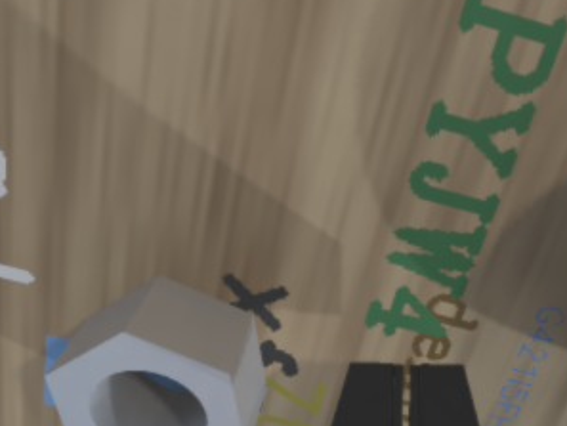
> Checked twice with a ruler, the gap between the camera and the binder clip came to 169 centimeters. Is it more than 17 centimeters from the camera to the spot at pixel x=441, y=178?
No.
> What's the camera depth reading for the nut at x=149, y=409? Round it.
14 centimeters.
